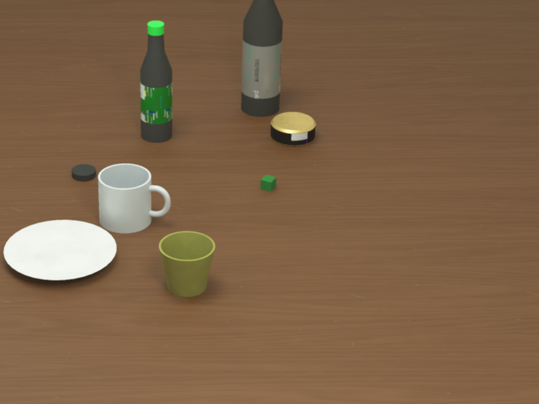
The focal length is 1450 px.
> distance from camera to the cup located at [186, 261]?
2.25 m
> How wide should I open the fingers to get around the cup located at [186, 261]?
0.08 m
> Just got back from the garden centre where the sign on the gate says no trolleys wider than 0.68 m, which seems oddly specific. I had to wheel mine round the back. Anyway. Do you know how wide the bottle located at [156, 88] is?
0.06 m
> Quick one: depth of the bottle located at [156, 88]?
2.69 m
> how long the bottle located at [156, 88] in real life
0.24 m
